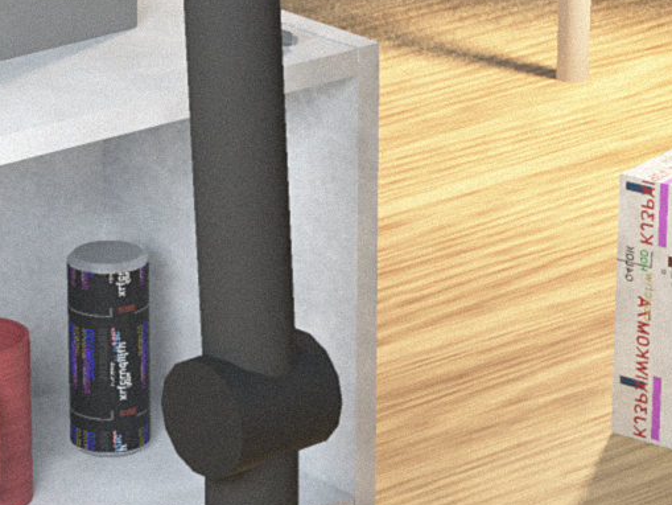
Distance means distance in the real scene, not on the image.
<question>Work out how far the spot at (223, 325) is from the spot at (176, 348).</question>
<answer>around 0.44 m</answer>
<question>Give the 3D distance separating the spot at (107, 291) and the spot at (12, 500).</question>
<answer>around 0.15 m</answer>
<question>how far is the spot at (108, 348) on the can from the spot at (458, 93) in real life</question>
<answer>around 0.89 m</answer>
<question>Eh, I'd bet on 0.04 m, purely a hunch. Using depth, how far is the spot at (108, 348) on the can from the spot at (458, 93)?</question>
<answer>around 0.89 m</answer>
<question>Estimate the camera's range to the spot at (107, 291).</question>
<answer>around 2.36 m</answer>
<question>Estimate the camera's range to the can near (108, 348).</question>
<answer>around 2.37 m</answer>
